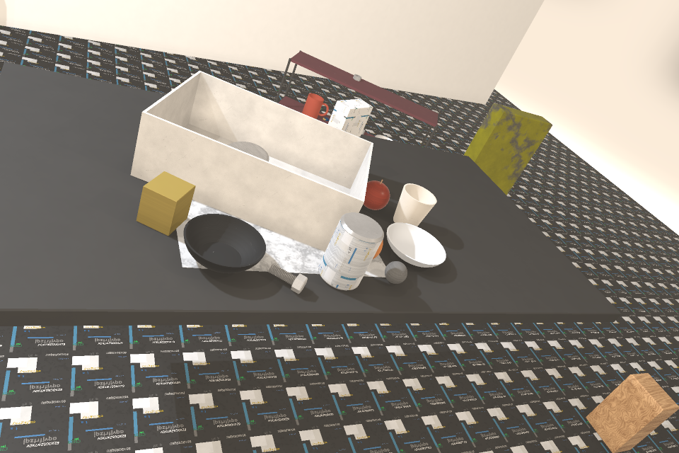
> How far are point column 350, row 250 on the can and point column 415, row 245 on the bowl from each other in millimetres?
Approx. 279 millimeters
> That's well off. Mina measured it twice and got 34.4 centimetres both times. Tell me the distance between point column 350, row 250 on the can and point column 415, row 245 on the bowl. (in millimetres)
344 millimeters
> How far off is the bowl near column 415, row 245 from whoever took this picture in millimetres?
Approx. 1263 millimeters
